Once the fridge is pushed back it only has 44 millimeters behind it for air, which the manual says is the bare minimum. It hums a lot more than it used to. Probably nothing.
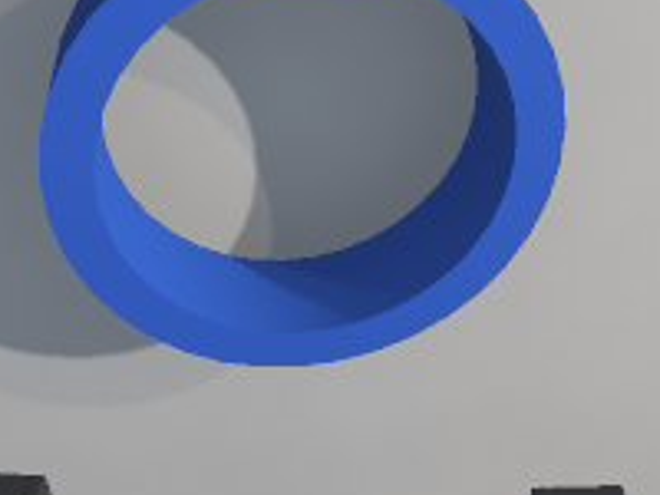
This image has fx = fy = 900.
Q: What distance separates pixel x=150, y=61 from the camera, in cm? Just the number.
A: 16.5
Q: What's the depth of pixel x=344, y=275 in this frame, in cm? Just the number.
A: 19.3
